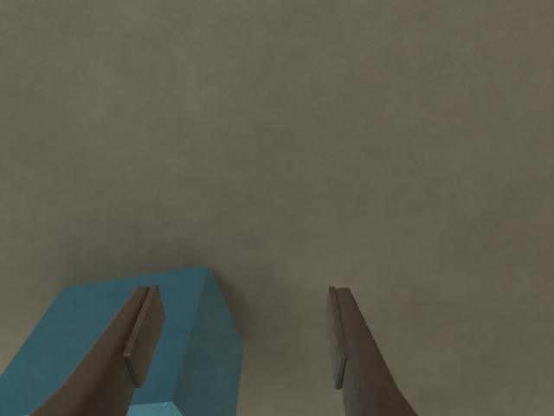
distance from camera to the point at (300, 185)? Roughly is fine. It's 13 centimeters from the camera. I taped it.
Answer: 13 centimeters
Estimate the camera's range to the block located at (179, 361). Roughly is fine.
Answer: ~12 centimeters
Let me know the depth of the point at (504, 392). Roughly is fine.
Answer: ~20 centimeters
